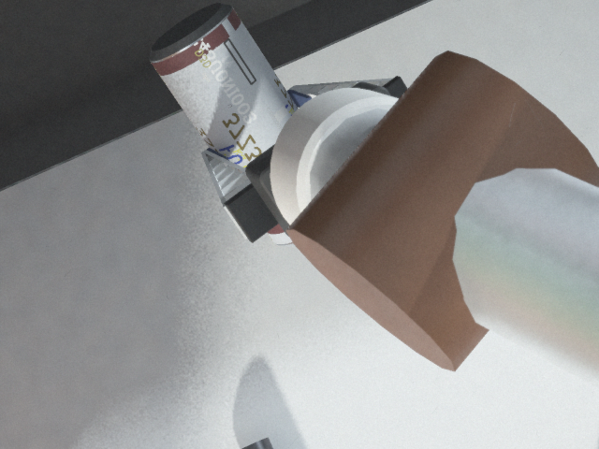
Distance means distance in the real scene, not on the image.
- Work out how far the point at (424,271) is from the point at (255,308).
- 42.7 centimeters.
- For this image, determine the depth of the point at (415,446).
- 94.3 centimeters.
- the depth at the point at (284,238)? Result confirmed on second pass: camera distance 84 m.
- Roughly 83.5 centimeters. The 84 m figure must have the wrong number or unit.
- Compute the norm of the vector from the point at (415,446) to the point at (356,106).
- 36 centimeters.
